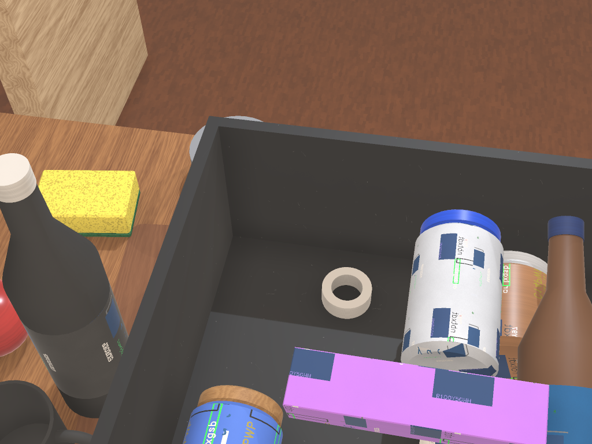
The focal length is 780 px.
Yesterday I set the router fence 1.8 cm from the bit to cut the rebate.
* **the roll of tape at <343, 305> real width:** 5 cm.
